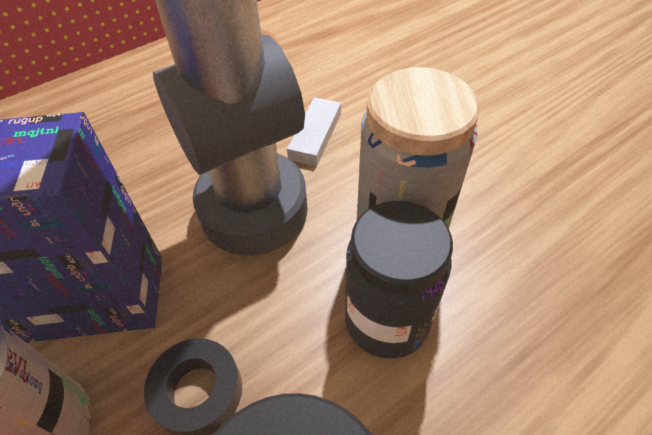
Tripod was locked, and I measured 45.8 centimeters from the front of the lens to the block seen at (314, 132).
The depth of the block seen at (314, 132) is 45.8 centimeters.
